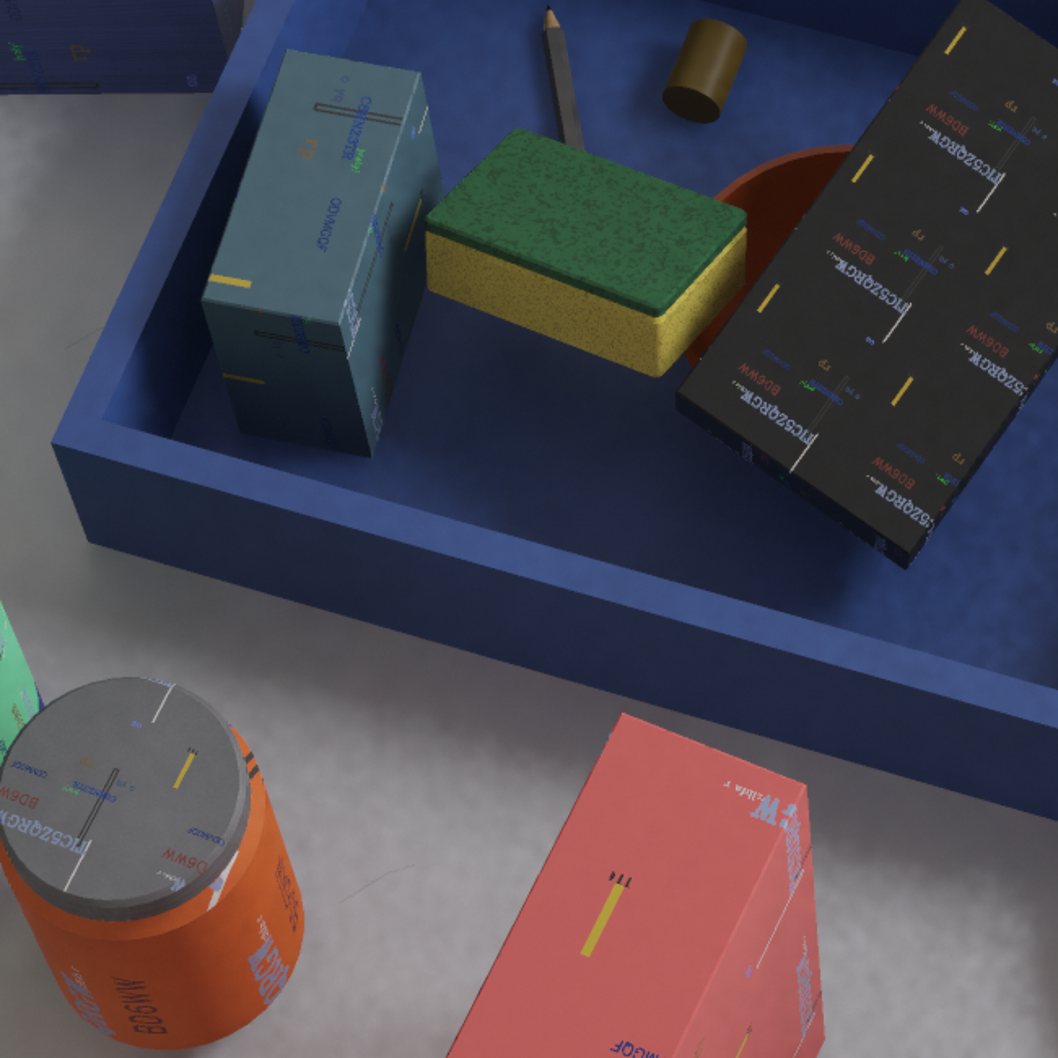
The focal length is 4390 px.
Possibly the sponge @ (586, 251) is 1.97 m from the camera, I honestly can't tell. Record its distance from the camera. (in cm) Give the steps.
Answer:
Actual size ≈ 10.6 cm
Endpoints: (446, 195), (725, 303)
Size in pixels = √((725 − 446)² + (303 − 195)²) = 299 px
Distance = focal length × actual size / size in pixels = 4390 × 10.6 / 299 = 155.6 cm
